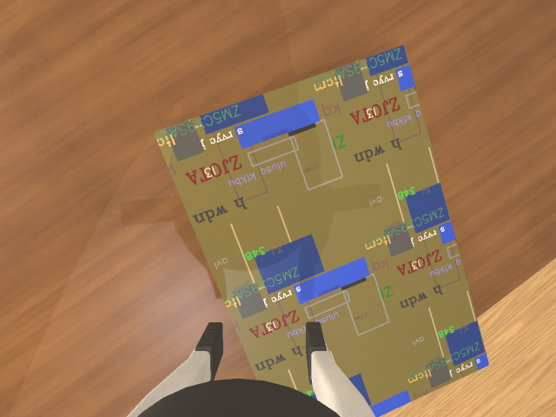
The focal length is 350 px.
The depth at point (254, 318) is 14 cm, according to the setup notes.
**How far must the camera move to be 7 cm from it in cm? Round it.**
7 cm

